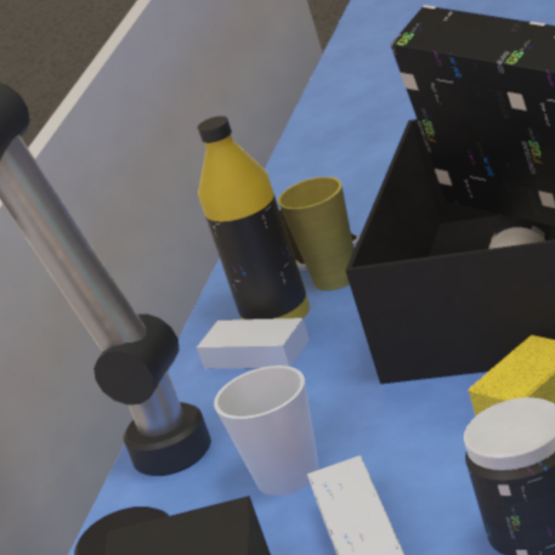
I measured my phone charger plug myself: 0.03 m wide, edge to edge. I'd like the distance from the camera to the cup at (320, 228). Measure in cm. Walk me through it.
Physical span ≈ 5.5 cm
Endpoints: (294, 239), (349, 229)
Span in the image = √((349 − 294)² + (239 − 229)²) = 56 px
Focal length ≈ 1950 px
Depth = focal length × physical span / span in the image = 1950 × 5.5 / 56 = 191.5 cm
